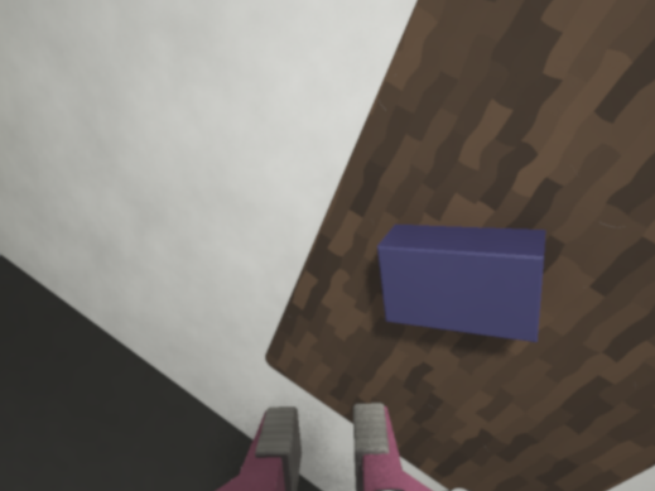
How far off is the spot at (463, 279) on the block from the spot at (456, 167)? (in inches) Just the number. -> 2.4
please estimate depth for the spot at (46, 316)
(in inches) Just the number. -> 26.6
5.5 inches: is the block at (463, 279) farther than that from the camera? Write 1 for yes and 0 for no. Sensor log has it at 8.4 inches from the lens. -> 1
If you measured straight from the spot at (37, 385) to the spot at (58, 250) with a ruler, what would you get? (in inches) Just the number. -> 10.5
